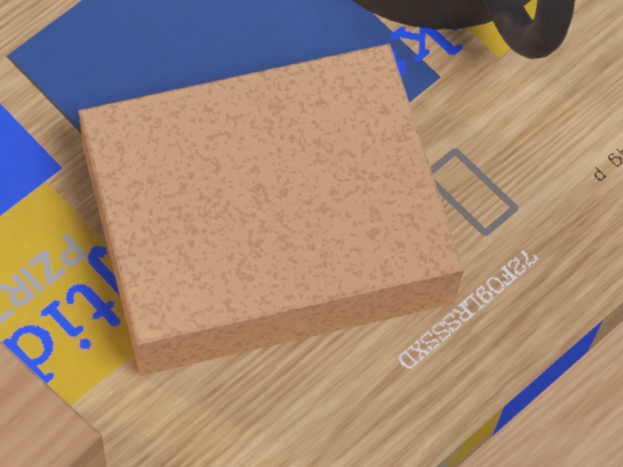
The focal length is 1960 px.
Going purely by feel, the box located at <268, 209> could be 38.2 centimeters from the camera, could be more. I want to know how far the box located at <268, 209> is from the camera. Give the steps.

Physical size ≈ 9.1 cm
Endpoints: (107, 243), (430, 169)
Size in pixels = √((430 − 107)² + (243 − 169)²) = 331 px
Distance = focal length × physical size / size in pixels = 1960 × 9.1 / 331 = 53.9 cm
